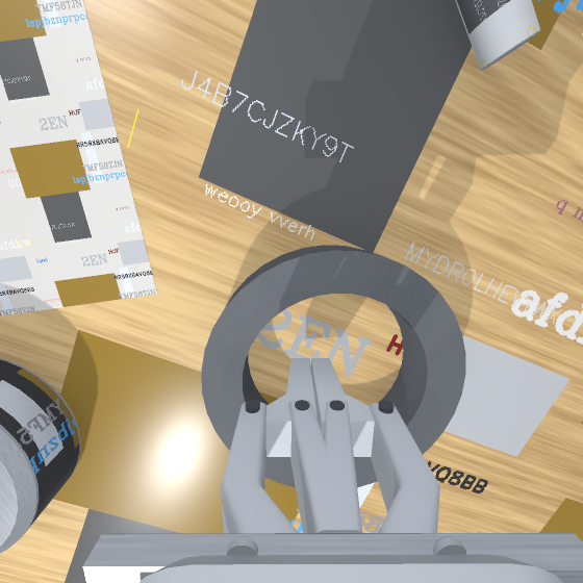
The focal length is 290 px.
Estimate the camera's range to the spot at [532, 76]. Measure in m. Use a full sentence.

The depth of the spot at [532, 76] is 0.118m.

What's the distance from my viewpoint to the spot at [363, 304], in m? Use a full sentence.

The spot at [363, 304] sits 0.137m from the camera.

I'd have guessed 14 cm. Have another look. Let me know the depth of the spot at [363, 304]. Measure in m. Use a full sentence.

The distance from the camera to the spot at [363, 304] is 0.137m.

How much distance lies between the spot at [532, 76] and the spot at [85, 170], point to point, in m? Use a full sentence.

Taking depth into account, the spot at [532, 76] and the spot at [85, 170] are 0.184m apart.

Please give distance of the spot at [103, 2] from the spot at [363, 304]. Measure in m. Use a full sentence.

The Euclidean distance from the spot at [103, 2] to the spot at [363, 304] measures 0.153m.

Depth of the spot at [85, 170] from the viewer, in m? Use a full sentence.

The camera depth at the spot at [85, 170] is 0.118m.

